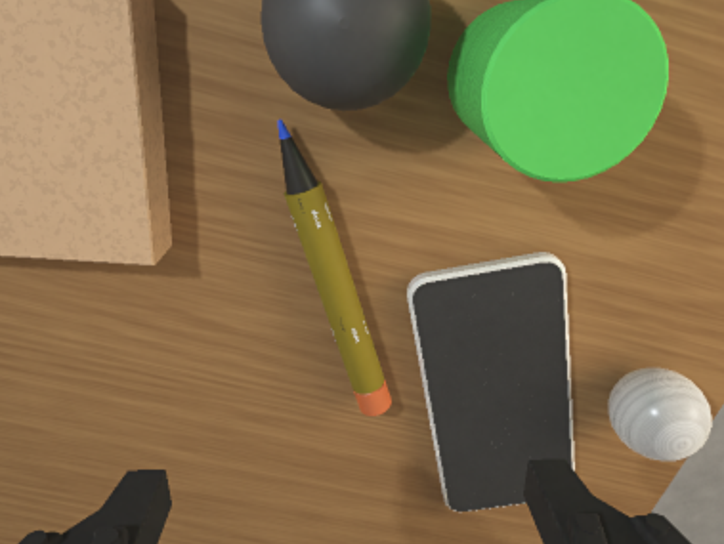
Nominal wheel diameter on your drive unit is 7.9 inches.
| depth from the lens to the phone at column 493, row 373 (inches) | 10.4 |
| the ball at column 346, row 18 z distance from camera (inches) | 5.9 |
